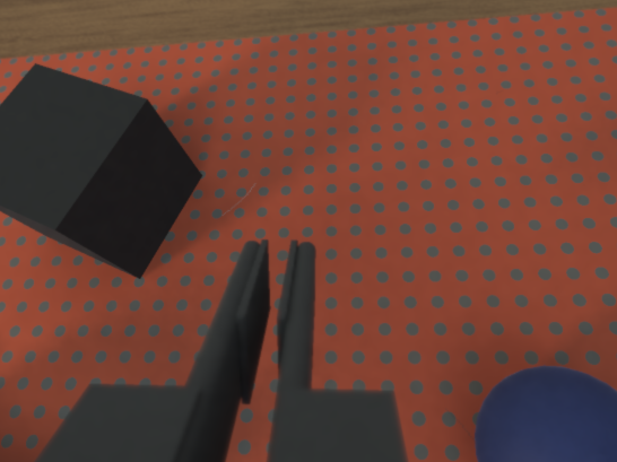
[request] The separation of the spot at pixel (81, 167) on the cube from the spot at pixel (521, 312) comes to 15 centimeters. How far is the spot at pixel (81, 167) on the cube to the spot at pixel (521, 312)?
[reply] 15 centimeters
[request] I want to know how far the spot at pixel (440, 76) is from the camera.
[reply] 18.9 centimeters
